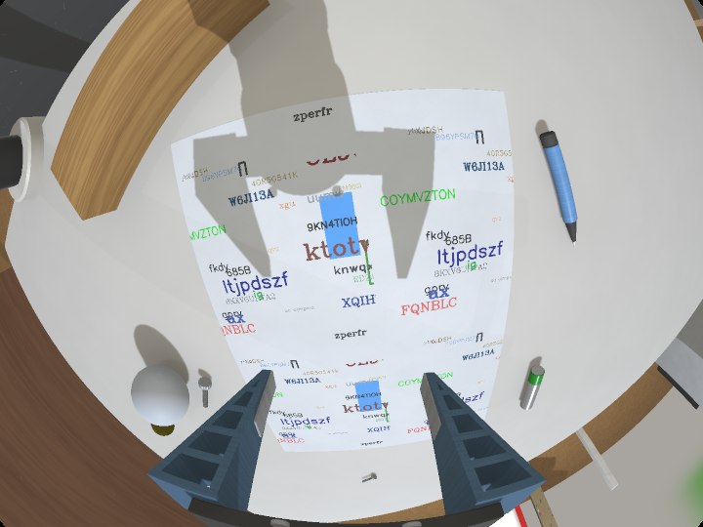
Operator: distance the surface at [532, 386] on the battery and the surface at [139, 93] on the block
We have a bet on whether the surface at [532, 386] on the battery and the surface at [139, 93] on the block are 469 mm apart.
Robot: 357 mm.
